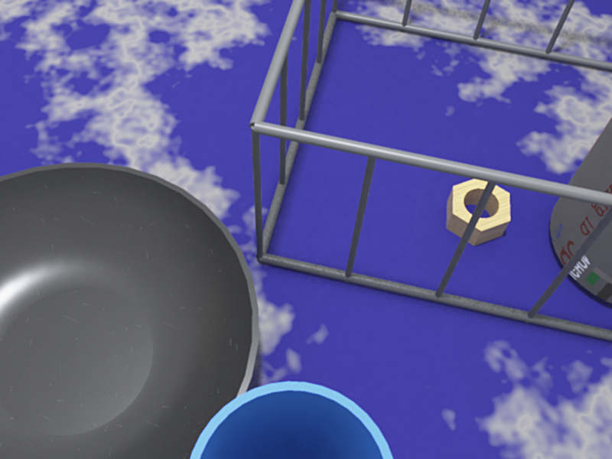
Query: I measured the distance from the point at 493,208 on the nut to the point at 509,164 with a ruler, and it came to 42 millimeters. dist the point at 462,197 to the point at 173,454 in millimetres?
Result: 208
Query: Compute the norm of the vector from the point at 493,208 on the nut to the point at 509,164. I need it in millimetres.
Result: 42
